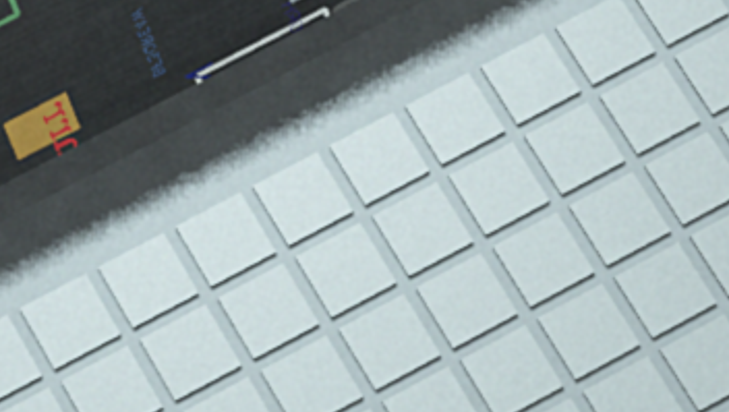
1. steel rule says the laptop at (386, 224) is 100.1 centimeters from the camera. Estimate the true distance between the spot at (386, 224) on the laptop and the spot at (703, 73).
Roughly 9.2 centimeters.
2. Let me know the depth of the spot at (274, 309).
Roughly 99.3 centimeters.
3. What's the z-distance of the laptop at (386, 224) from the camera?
100.1 centimeters.
